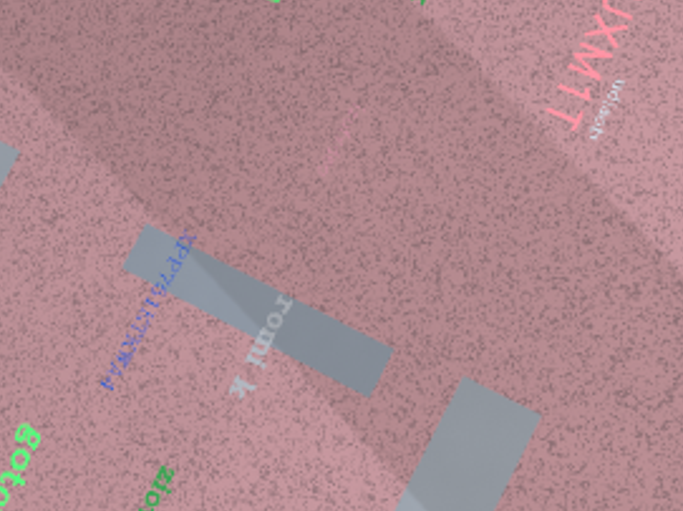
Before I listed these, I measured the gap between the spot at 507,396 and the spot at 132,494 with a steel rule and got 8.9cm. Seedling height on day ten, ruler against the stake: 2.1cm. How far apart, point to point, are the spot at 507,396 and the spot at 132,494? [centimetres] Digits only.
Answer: 8.9
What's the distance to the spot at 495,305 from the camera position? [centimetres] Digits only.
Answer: 28.5
